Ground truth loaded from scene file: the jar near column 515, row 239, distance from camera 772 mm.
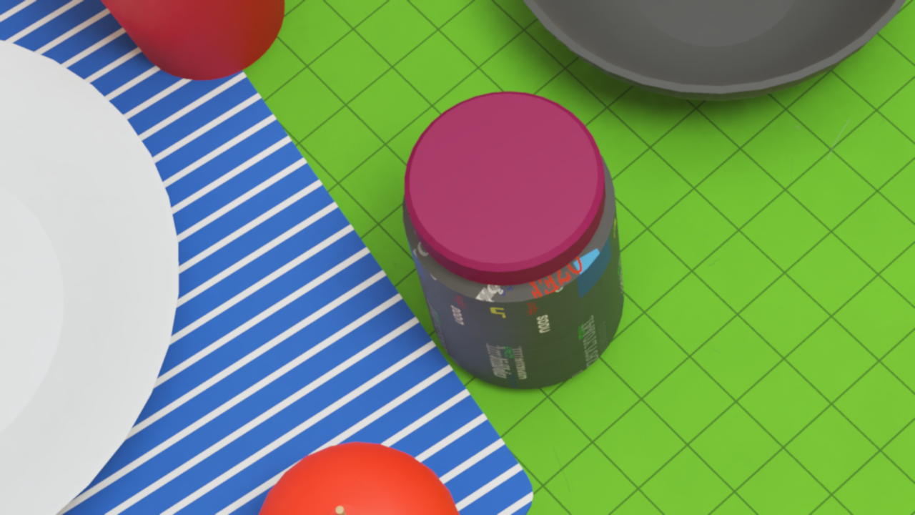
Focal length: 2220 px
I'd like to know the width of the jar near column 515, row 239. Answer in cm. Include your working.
Depth ~ 77.2 cm (as stated)
Endpoints: (415, 265), (616, 215)
Size in the image = sqrt((616 - 415)**2 + (265 - 215)**2) = 207 px
Real size = depth * size in the image / focal length = 77.2 * 207 / 2220 = 7.2 cm
